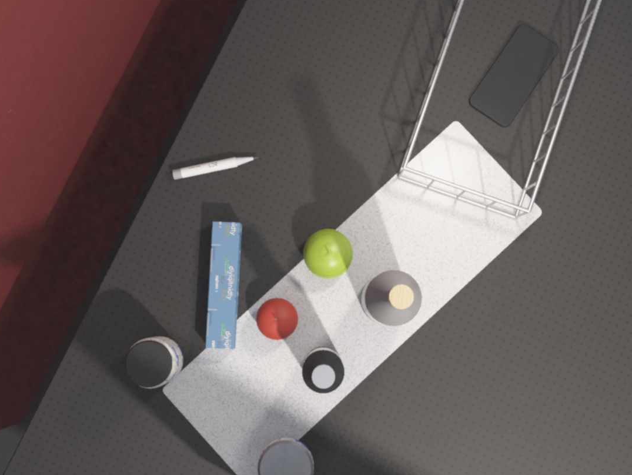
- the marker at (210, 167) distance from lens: 142.6 cm
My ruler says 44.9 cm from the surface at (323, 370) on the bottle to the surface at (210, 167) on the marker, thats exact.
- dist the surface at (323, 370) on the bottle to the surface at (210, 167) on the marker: 44.9 cm
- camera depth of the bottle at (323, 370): 130.2 cm
